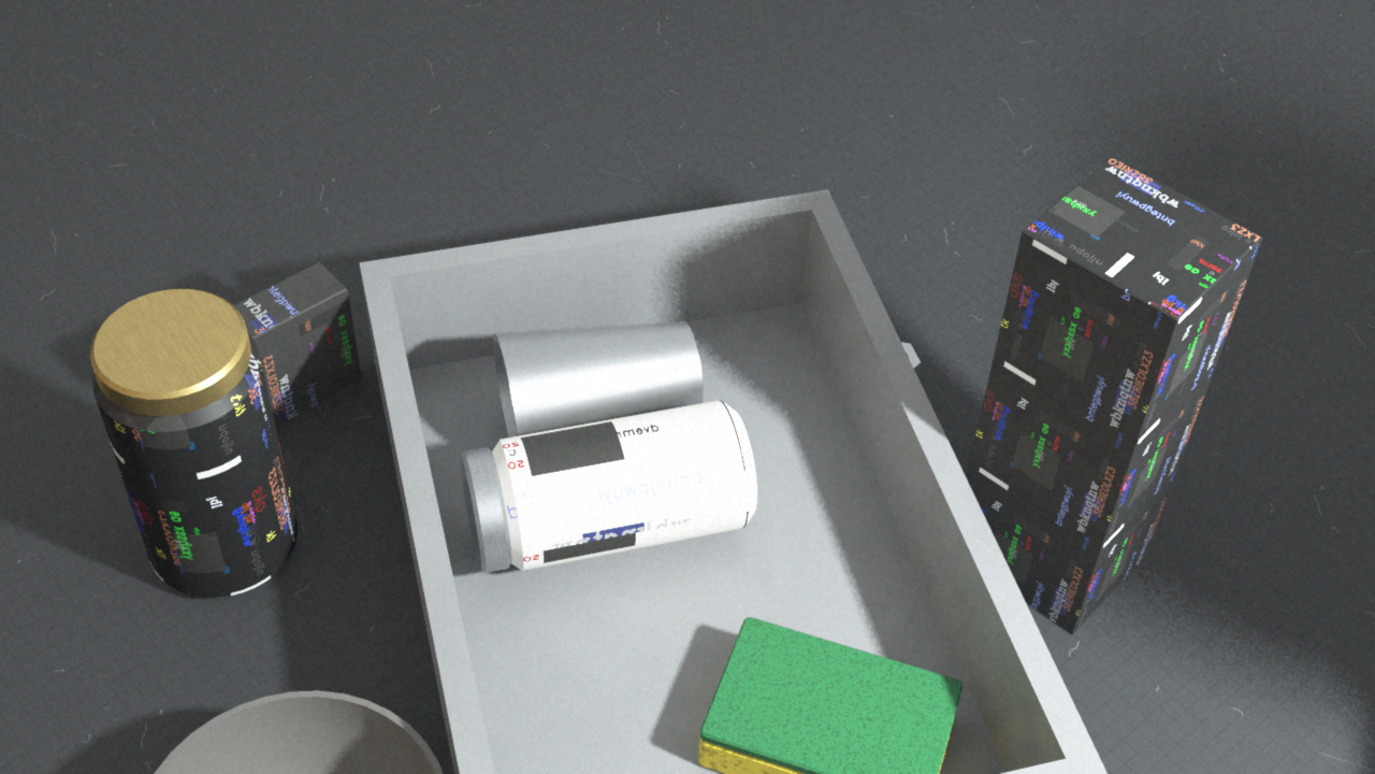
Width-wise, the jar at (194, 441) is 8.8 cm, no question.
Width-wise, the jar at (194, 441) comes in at 8.8 cm.
